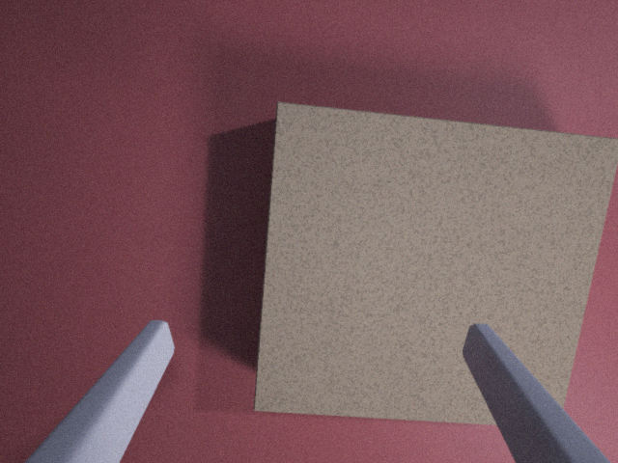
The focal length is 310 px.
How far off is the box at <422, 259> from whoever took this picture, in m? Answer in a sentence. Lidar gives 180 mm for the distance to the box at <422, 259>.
I'll go with the given 0.18 m.
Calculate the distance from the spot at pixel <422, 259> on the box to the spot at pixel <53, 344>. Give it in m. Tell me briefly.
Straight line: 0.253 m.
